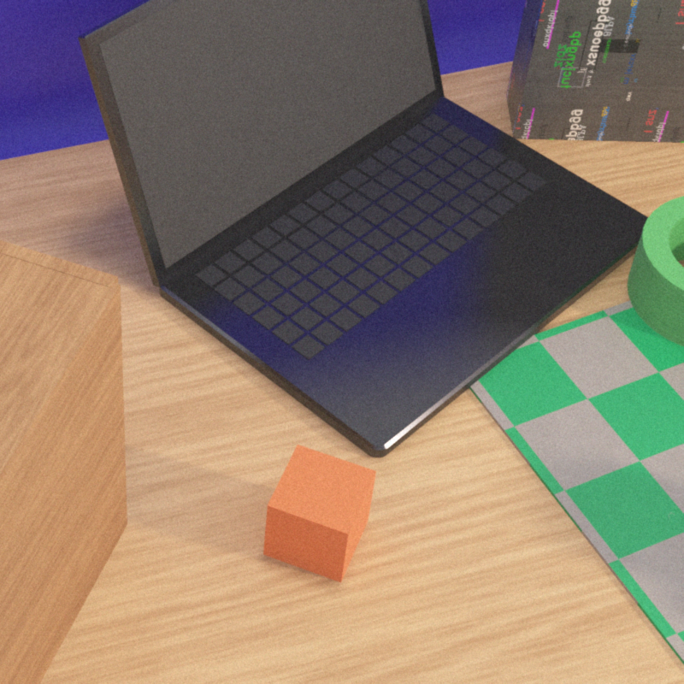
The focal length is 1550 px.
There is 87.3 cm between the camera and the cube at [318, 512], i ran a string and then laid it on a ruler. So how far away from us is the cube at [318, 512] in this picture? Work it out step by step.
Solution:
Depth = 87.3 cm (given)
There's nothing to calculate: the depth is 87.3 cm.
